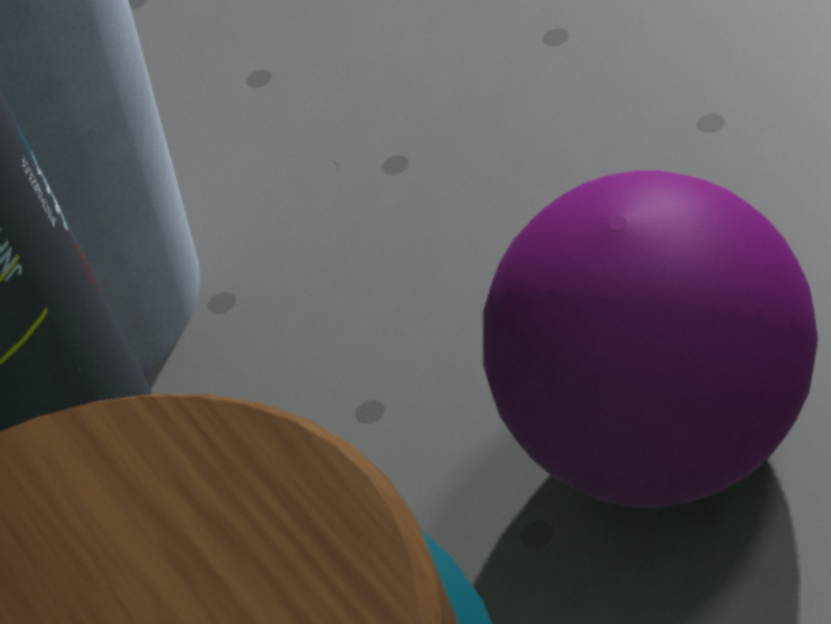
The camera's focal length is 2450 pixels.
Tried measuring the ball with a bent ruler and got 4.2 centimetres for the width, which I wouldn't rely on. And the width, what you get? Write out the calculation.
Distance: about 40.4 cm
Opposite edges: (482, 338), (816, 338)
Span in pixels = 816 - 482 = 334 px
Real span = distance * span in pixels / focal length = 40.4 * 334 / 2450 = 5.5 cm
